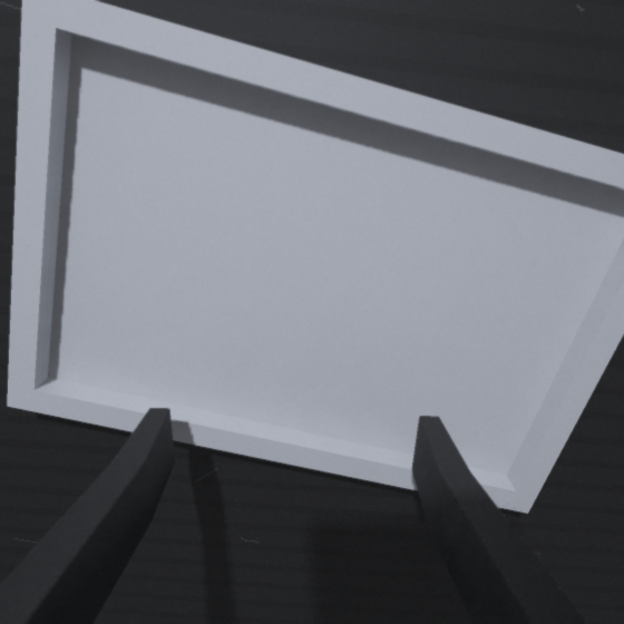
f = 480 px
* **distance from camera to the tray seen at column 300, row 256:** 14 centimetres.
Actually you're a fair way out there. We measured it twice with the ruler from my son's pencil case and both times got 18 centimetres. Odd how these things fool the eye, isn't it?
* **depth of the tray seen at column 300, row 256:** 18 centimetres.
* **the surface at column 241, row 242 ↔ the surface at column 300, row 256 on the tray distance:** 2 centimetres.
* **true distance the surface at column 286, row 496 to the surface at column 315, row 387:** 6 centimetres.
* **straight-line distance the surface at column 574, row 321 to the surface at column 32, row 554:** 19 centimetres.
